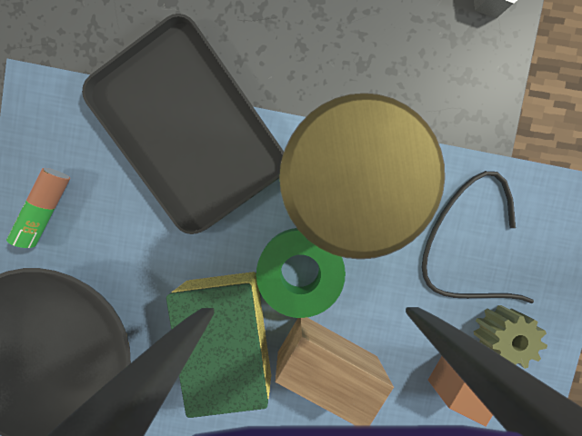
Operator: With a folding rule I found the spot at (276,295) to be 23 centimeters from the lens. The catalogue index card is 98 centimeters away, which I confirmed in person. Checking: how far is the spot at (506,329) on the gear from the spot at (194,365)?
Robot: roughly 26.2 centimeters
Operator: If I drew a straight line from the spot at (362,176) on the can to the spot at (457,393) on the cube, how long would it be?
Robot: roughly 22.3 centimeters
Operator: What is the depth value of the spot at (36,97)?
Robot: roughly 23.9 centimeters
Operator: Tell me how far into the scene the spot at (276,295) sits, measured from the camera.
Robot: 23 centimeters
